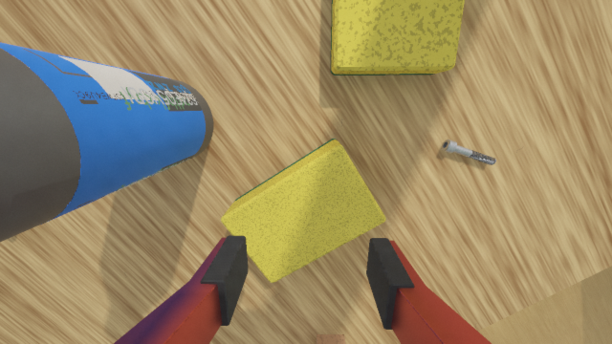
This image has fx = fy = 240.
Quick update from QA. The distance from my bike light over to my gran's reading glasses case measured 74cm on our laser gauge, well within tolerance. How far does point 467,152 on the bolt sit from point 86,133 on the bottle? Approximately 21.3cm.
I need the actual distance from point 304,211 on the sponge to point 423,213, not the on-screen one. Approximately 10.5cm.
